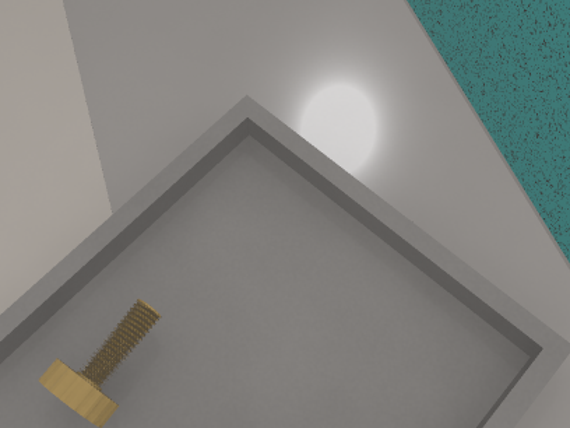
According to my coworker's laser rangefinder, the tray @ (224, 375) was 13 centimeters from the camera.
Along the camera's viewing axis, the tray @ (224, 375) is 13 centimeters out.
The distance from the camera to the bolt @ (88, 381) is 12 centimeters.
